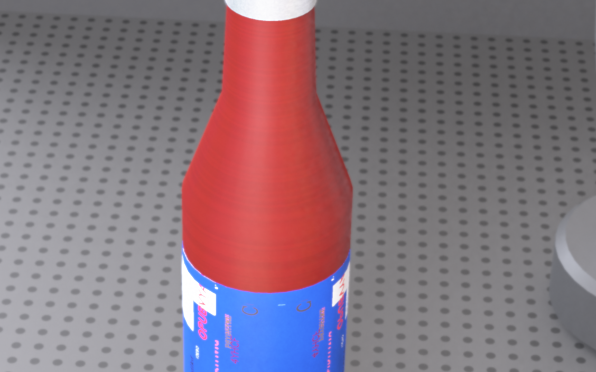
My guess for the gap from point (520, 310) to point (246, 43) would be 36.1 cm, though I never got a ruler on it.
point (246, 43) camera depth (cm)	58
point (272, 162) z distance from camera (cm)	59.6
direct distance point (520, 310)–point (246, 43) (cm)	26.5
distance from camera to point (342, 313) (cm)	64.6
